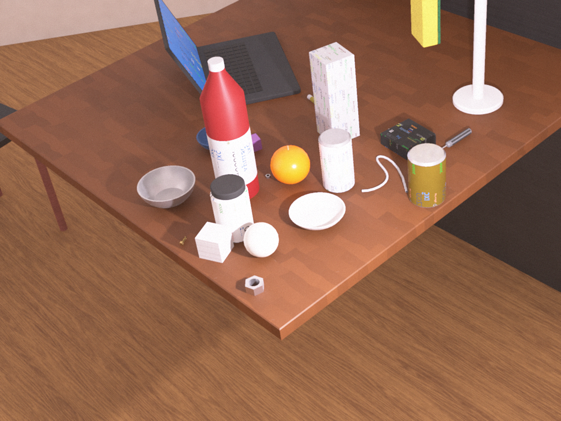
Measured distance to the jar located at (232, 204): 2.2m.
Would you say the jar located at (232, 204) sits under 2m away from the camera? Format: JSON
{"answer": false}
